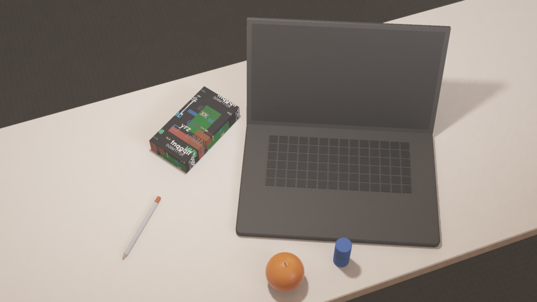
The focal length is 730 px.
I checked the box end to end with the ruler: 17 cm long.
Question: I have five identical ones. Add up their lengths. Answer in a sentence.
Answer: That comes to 85 cm.

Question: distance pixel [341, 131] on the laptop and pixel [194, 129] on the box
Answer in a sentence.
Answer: Going straight from pixel [341, 131] on the laptop to pixel [194, 129] on the box covers 28.5 cm.

